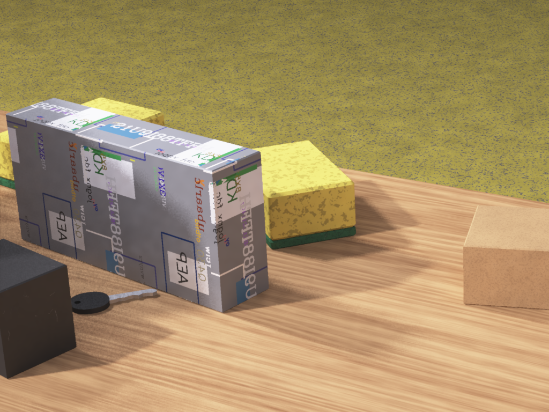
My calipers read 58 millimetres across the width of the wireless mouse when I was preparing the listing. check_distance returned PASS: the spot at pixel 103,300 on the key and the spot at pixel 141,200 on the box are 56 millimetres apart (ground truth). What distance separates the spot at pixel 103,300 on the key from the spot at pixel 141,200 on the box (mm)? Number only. 56
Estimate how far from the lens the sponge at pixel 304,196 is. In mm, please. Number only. 797
